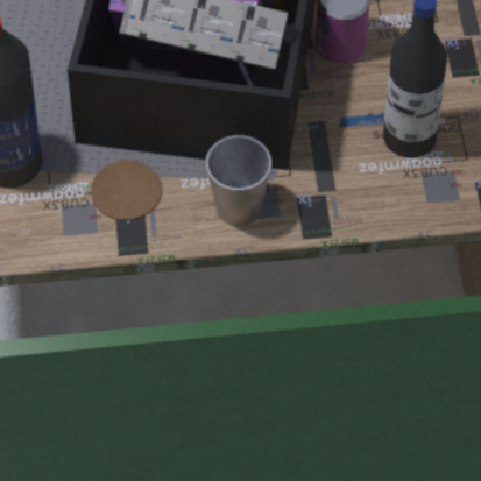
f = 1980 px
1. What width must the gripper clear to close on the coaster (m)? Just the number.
0.1
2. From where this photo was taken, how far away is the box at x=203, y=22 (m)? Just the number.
2.63
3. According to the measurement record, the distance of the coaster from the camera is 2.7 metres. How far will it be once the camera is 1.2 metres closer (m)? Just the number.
1.5
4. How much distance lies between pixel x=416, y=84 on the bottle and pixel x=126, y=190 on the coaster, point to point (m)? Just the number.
0.43
